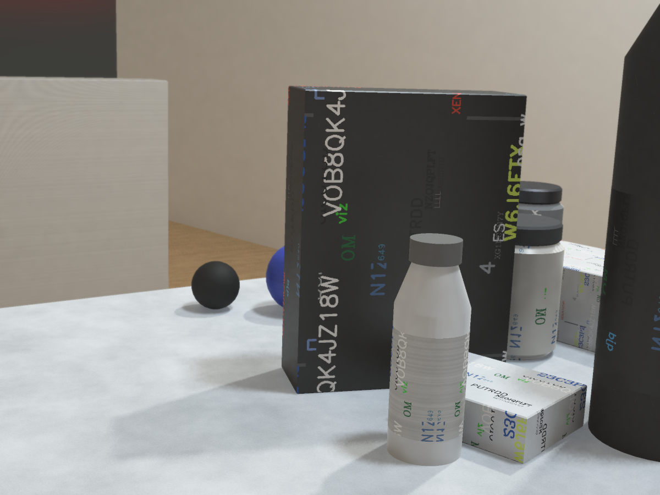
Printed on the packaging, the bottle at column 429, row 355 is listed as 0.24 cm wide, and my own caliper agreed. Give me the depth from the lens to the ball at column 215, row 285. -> Around 79.9 cm
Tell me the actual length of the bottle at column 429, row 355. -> Around 13.2 cm
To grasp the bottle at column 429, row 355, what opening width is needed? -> Roughly 4.3 cm. The 0.24 cm figure must have the wrong number or unit.
